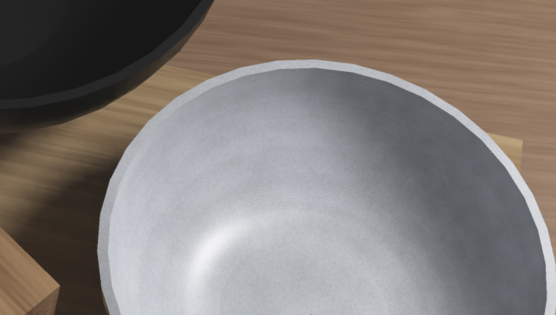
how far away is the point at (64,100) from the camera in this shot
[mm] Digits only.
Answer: 618
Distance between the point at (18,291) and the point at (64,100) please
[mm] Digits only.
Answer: 61
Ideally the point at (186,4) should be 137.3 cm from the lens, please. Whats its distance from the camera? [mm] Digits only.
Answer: 674
